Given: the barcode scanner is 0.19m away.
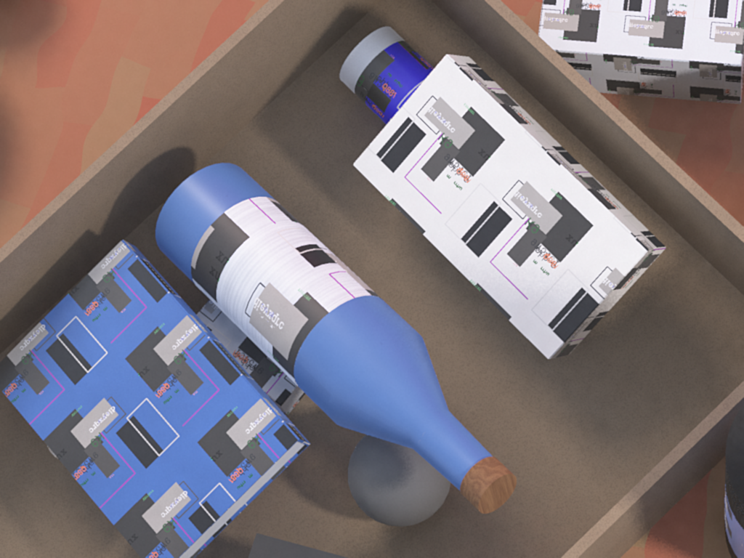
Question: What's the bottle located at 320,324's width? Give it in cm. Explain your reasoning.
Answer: Distance from the camera ≈ 156.8 cm
Edges: (300, 387), (383, 300)
Apparent size = √((383 − 300)² + (387 − 300)²) = 120 px
Focal length ≈ 2530 px
Physical size = distance from the camera × apparent size ÷ focal length = 156.8 × 120 ÷ 2530 = 7.4 cm
